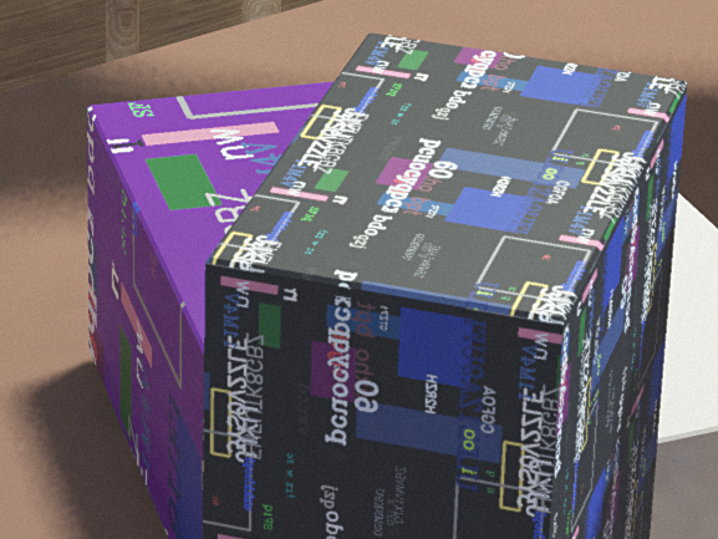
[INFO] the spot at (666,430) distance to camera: 78.8 centimetres
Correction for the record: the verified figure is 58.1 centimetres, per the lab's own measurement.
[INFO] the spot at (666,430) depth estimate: 58.1 centimetres
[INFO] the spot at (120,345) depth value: 65.6 centimetres
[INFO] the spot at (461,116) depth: 48.3 centimetres
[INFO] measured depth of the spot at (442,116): 48.3 centimetres
